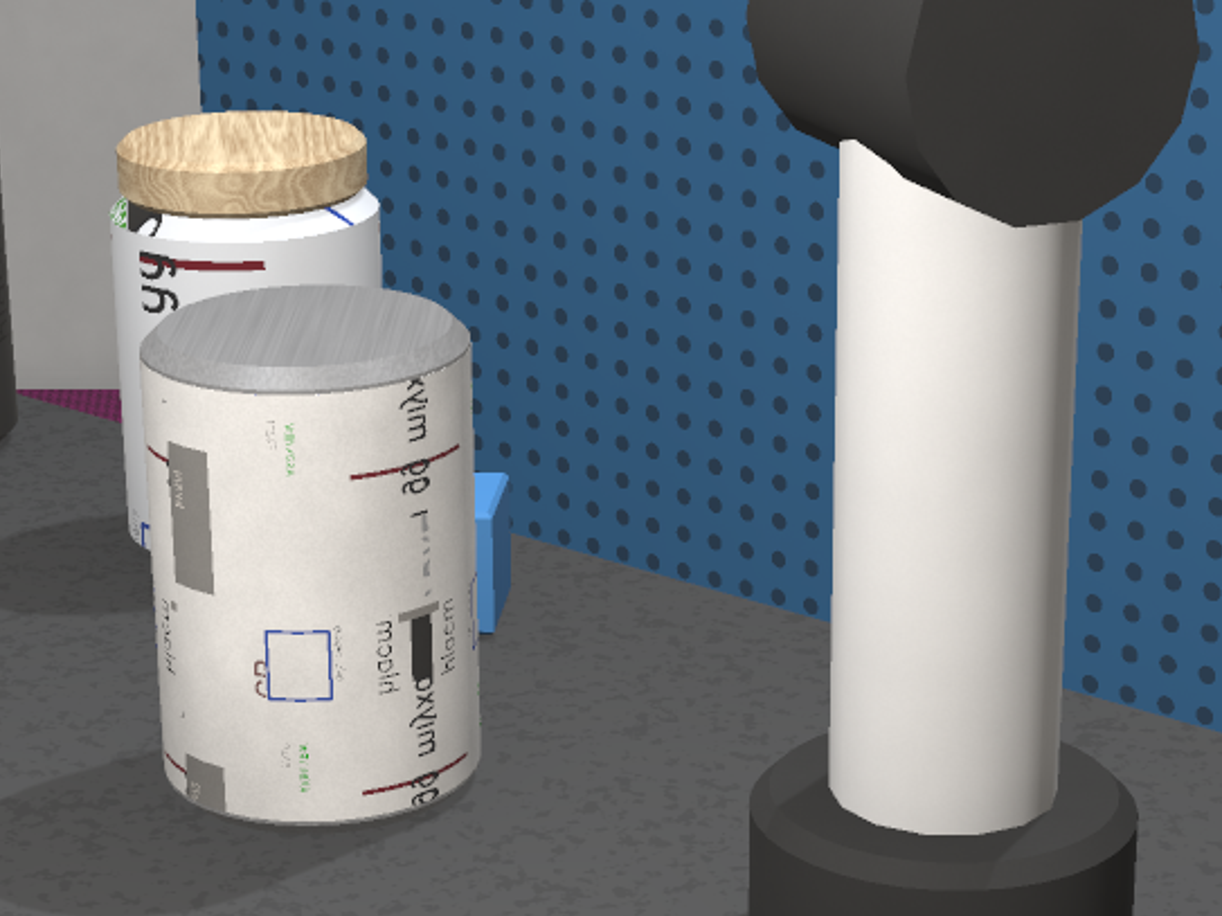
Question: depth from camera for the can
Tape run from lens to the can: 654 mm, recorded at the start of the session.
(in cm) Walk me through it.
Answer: Depth = 65.4 cm, as given
There's nothing to calculate: the depth is 65.4 cm.
